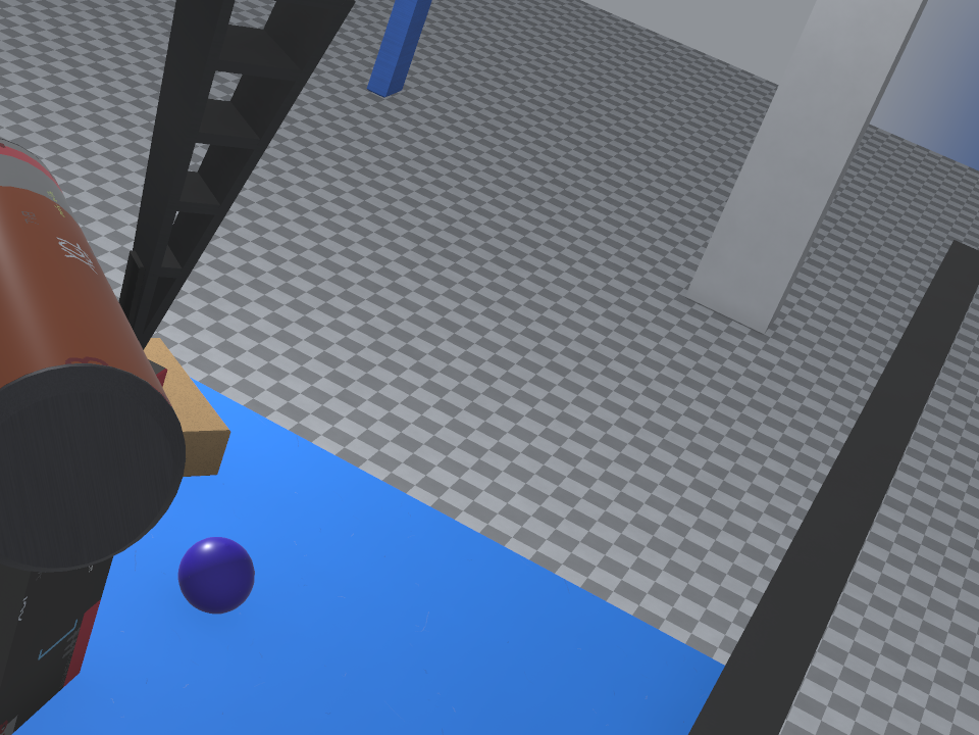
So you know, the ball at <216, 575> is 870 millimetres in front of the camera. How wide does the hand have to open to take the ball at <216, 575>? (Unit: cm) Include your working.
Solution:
Distance from the camera = 87.0 cm, as given
Opposite edges: (178, 575), (254, 575)
Size in pixels = 254 − 178 = 76 px
Focal length ≈ 1700 px
Actual size = distance from the camera × size in pixels / focal length = 87.0 × 76 / 1700 = 3.9 cm
